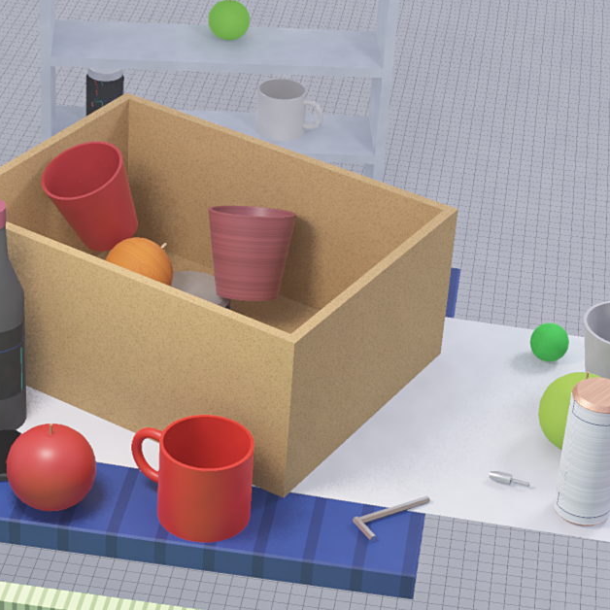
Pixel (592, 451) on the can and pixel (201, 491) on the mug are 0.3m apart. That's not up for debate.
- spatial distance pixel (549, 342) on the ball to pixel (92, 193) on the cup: 0.4m
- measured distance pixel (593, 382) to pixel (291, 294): 0.4m
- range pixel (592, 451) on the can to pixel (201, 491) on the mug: 0.3m
